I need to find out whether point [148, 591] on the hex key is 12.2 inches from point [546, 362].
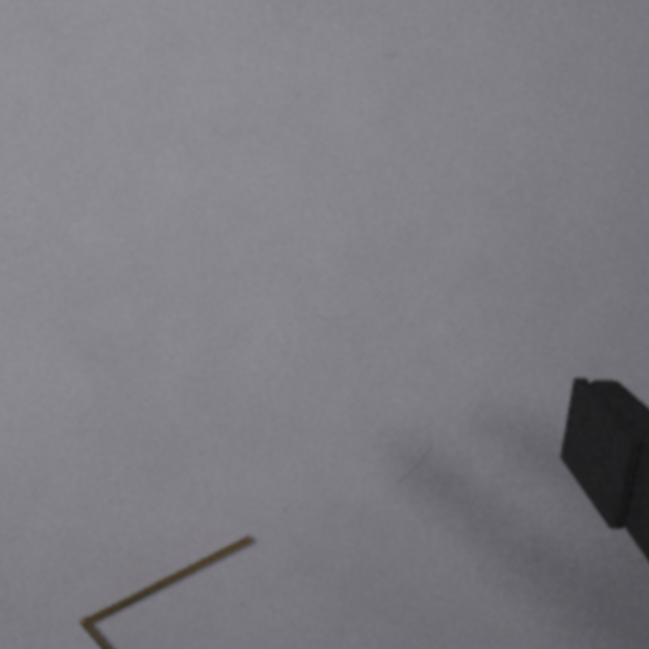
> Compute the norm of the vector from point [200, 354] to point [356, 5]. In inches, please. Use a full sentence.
The distance from point [200, 354] to point [356, 5] is 5.5 inches.
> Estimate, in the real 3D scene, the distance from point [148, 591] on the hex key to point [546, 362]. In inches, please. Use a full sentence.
The distance from point [148, 591] on the hex key to point [546, 362] is 7.6 inches.
